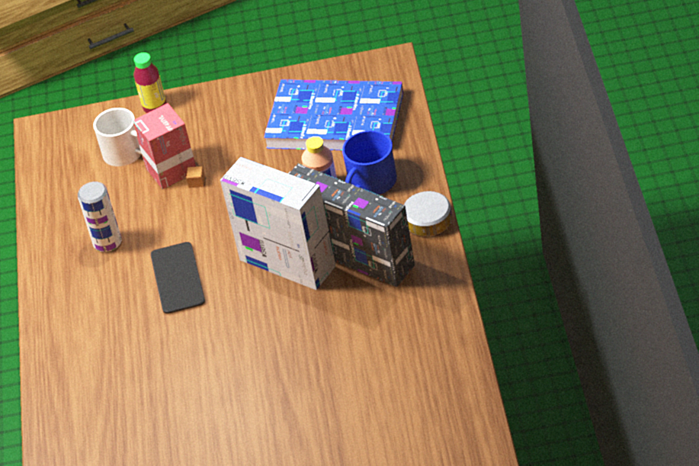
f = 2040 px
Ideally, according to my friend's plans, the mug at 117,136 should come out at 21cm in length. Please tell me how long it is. 11cm.
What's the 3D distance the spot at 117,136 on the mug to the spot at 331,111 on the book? 40cm.
